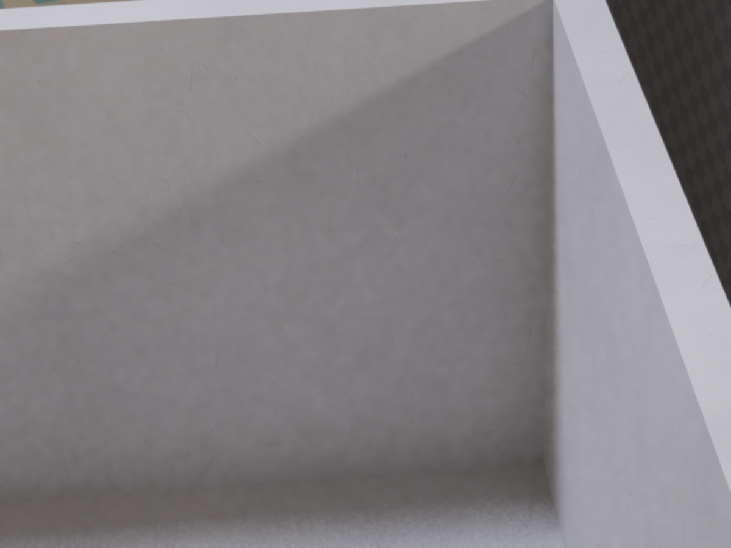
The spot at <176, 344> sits 61.3 cm from the camera.
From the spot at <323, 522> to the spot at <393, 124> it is 13.4 cm.
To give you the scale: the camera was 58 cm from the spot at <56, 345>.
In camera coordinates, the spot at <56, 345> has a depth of 58 cm.
